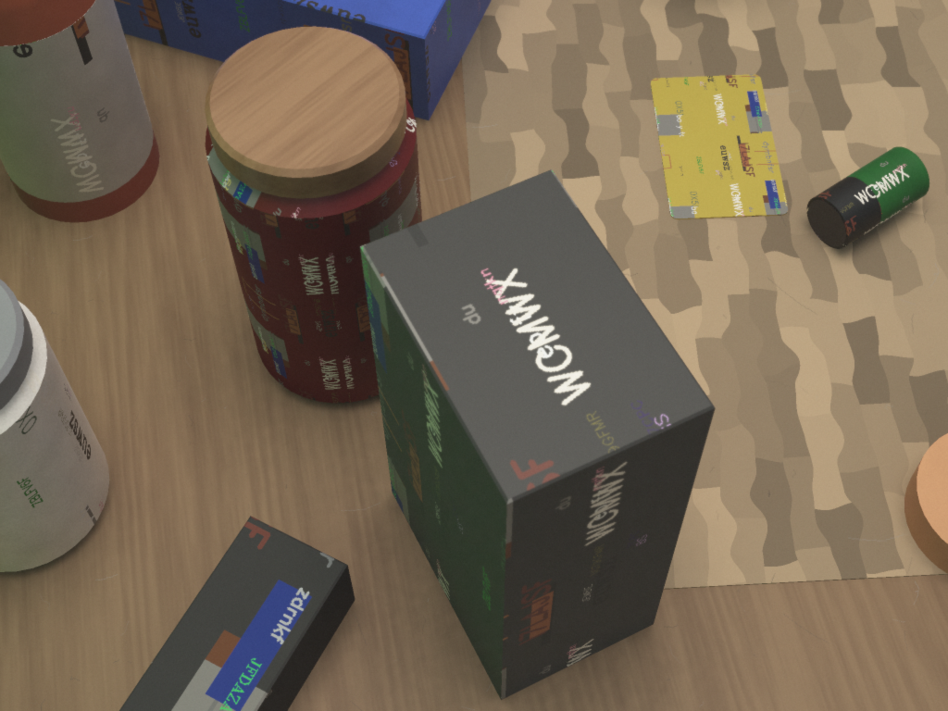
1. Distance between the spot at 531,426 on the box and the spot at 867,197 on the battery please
That's roughly 28.7 centimeters.
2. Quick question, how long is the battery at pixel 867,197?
Roughly 5.5 centimeters at its longest.
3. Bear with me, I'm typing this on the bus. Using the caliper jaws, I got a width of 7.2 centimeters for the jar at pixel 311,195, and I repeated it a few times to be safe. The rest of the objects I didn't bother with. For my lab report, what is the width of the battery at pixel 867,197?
2.5 centimeters wide.
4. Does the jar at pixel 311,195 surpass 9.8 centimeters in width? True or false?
False.
